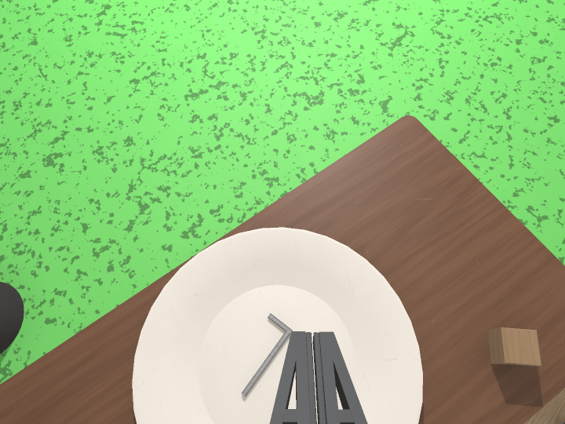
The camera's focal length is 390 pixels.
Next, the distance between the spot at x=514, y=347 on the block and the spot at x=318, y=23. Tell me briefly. About 45.2 centimeters.
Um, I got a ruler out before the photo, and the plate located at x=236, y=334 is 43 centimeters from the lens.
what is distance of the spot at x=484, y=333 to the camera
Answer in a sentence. The depth is 41.8 centimeters.
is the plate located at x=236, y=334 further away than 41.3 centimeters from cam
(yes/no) yes
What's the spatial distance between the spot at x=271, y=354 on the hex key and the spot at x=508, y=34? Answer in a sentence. I get 54.5 centimeters.
